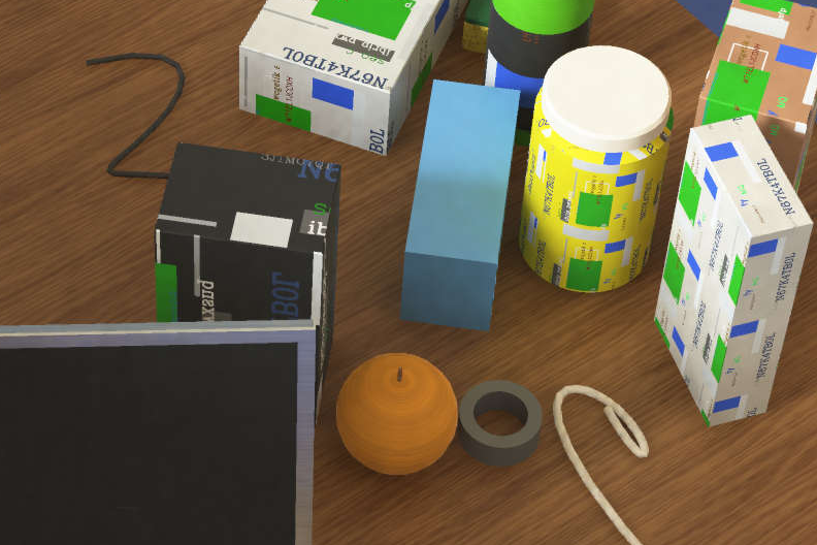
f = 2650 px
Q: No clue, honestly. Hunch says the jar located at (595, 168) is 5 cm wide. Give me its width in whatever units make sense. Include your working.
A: Depth ≈ 157.5 cm
Edges: (529, 158), (662, 180)
Size in the image = √((662 - 529)² + (180 - 158)²) = 135 px
Real size = depth × size in the image / focal length = 157.5 × 135 / 2650 = 8.0 cm
